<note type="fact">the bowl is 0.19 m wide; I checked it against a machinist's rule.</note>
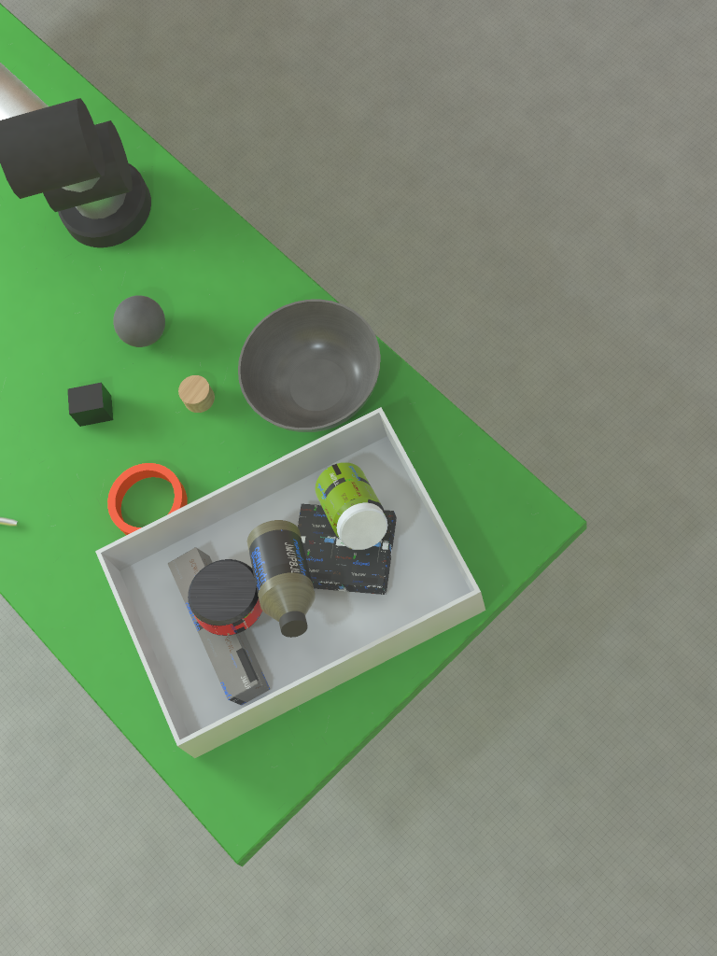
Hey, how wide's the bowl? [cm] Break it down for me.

Real span ≈ 19.0 cm (as stated)
So the width is 19.0 cm.
